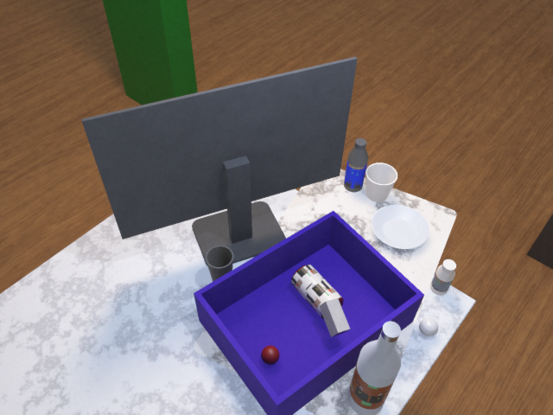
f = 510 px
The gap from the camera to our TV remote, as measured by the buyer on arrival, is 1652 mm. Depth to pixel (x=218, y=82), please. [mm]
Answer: ~3404 mm
